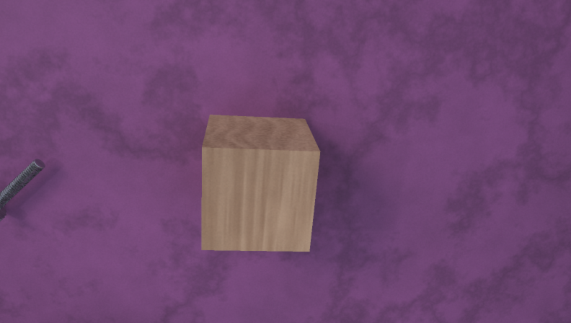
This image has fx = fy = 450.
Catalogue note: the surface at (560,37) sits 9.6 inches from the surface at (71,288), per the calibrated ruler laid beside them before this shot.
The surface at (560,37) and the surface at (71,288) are 9.6 inches apart.
